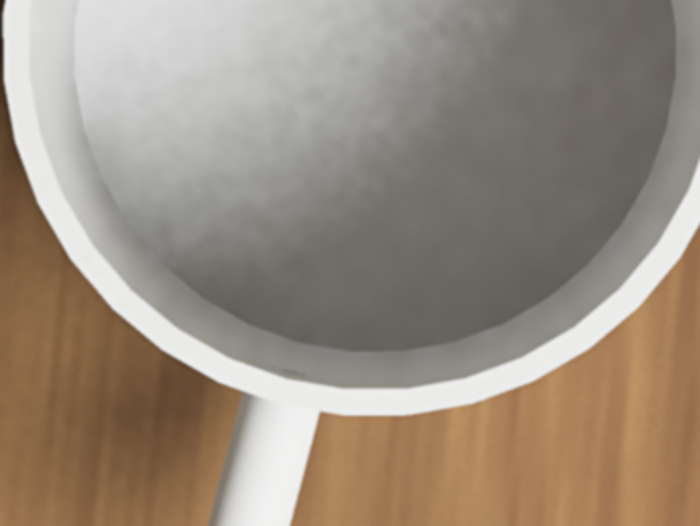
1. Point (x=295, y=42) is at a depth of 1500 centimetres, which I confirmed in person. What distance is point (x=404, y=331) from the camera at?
Estimated at 62 centimetres.
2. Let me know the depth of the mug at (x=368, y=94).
I'd say 61.9 centimetres.
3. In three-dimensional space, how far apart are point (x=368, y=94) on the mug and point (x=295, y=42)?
1.2 centimetres or so.
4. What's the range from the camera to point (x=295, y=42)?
I think there's been a mix-up: it looks like 61.9 centimetres, not 1500 centimetres.
